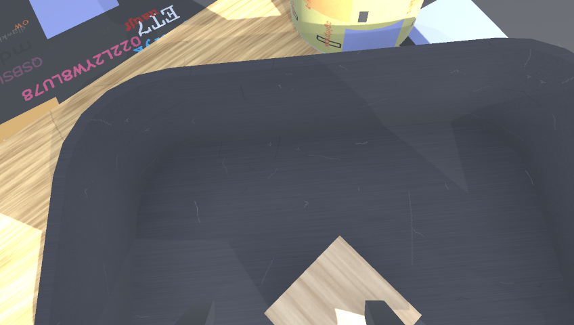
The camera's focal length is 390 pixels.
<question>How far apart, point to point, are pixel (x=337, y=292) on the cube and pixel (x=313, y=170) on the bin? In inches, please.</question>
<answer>2.8 inches</answer>
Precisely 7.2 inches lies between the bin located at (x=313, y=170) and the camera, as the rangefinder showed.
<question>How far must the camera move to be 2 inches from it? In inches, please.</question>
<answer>5.2 inches</answer>
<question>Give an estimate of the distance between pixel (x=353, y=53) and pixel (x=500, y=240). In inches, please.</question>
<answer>4.1 inches</answer>
